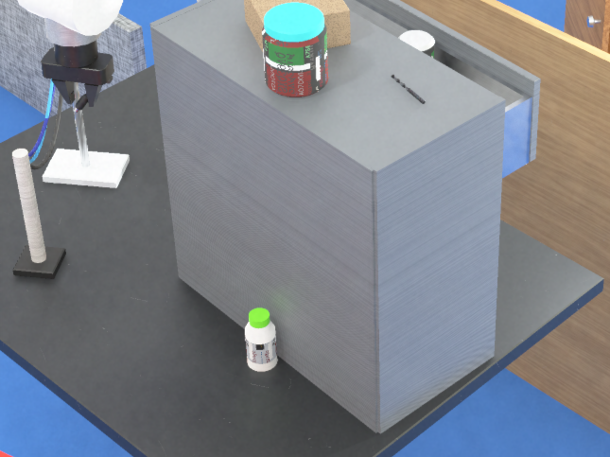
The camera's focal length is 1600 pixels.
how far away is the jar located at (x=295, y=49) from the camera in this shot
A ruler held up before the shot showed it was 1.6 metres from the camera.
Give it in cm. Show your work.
Distance = 160.0 cm (given)
There's nothing to calculate: the depth is 160.0 cm.
